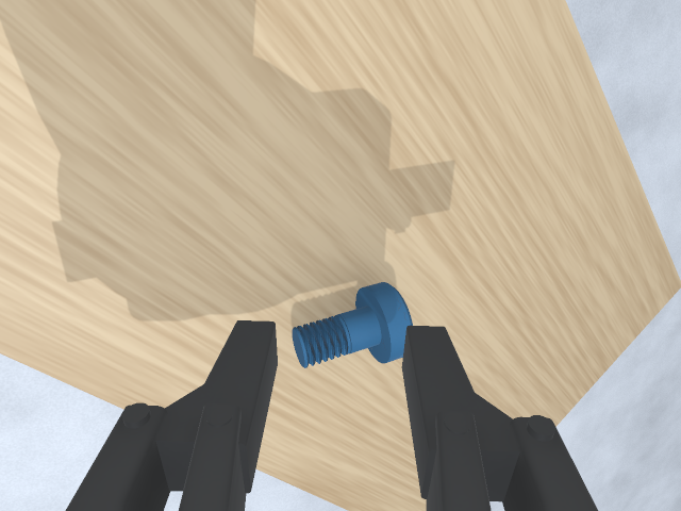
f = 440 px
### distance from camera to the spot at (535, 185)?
Approx. 20 centimetres.

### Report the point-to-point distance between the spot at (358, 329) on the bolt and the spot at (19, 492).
Approx. 13.3 centimetres.

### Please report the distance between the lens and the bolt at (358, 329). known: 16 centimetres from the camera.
16 centimetres.

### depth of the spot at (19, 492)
Approx. 15.4 centimetres.

